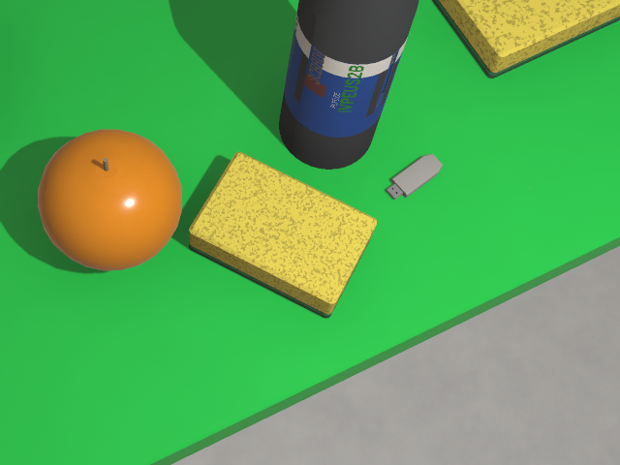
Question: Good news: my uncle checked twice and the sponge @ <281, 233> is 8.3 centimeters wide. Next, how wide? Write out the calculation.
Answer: Actual size = 8.3 cm (your figure)
Answer: 8.3 cm
